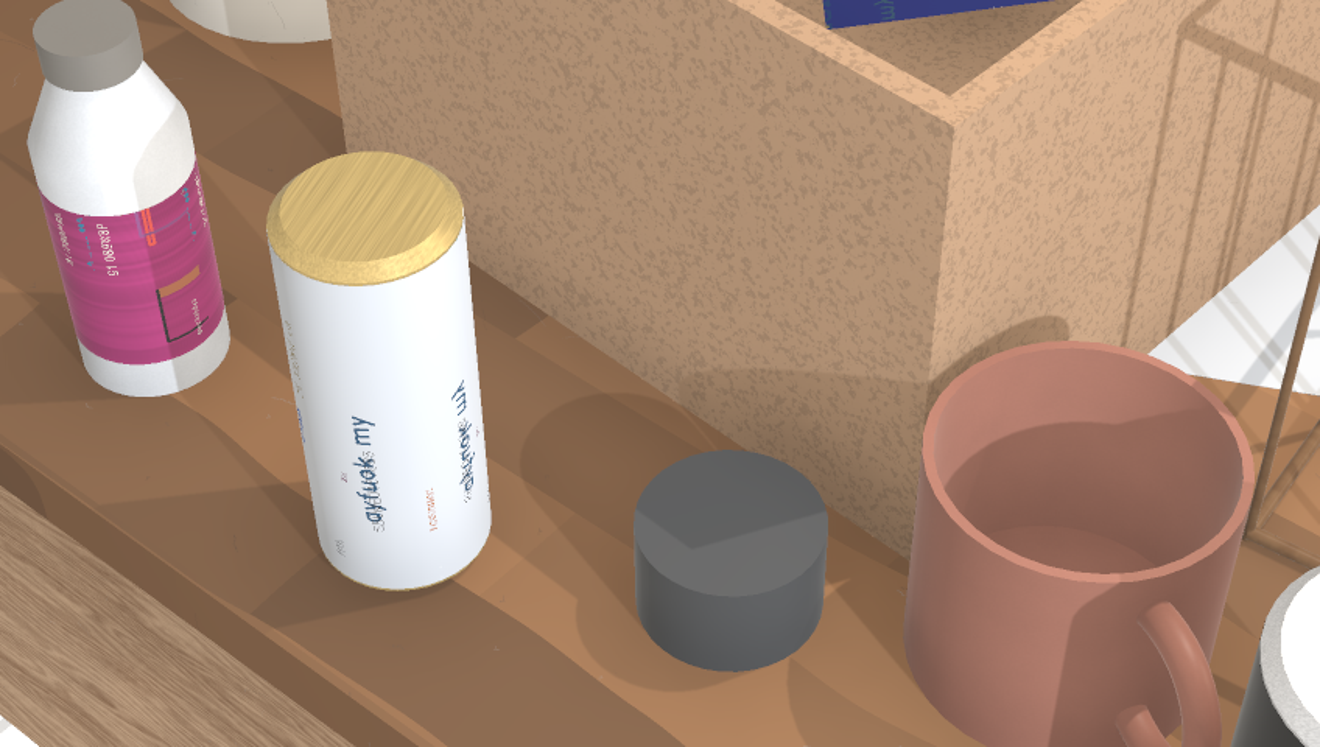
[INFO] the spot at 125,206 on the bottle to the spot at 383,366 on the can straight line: 12.4 cm.
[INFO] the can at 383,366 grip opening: 5.1 cm.
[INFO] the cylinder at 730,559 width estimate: 5.5 cm.
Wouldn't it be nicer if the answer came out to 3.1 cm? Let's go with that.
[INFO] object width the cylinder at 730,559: 5.5 cm.
